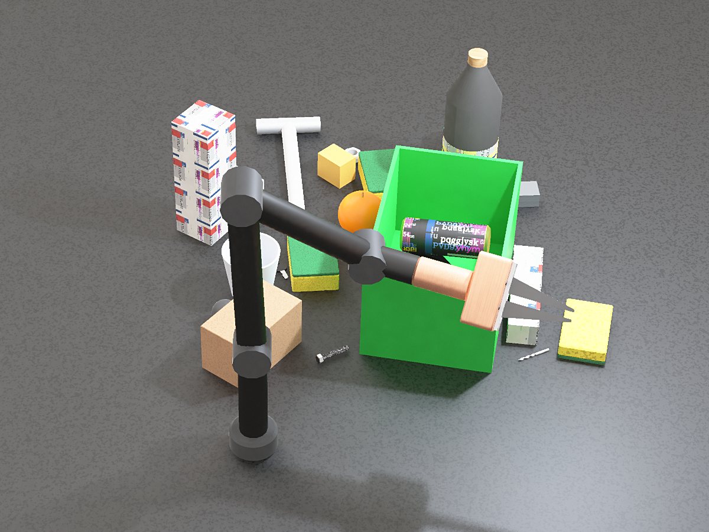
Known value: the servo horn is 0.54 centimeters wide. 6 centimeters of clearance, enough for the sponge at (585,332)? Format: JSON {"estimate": false}
